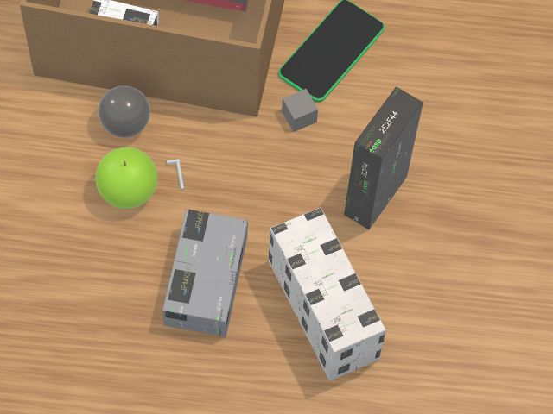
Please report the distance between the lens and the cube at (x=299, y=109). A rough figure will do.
It's about 7 ft away.
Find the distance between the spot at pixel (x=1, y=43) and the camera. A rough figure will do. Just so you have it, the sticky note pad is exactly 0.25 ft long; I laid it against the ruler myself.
That's 7 ft.
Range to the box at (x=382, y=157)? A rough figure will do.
I'd say 6 ft.
